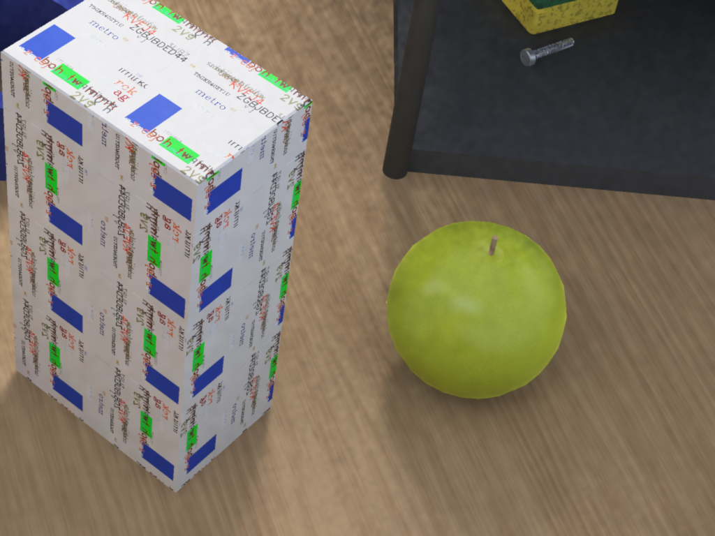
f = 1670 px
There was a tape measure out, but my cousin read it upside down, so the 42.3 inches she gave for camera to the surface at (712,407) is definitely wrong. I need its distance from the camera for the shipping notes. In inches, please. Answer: Close to 30.4 inches.
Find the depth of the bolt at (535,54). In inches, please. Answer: Estimated at 35.2 inches.
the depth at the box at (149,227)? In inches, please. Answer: Roughly 23.7 inches.
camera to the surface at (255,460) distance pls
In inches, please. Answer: 28.4 inches from the camera.
